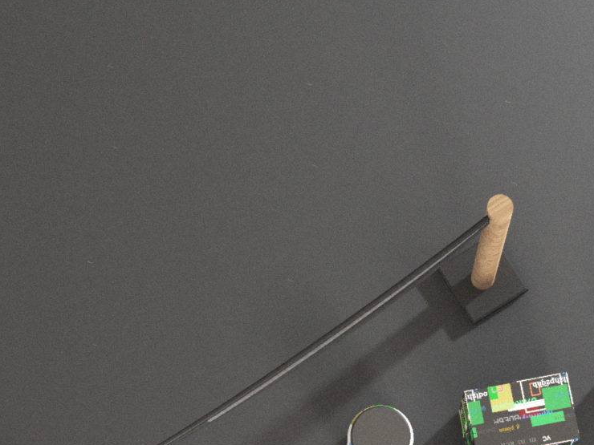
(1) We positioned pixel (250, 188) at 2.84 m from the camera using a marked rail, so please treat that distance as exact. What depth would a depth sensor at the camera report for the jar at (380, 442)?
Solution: 2.72 m
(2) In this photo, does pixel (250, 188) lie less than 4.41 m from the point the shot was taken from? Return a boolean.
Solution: true
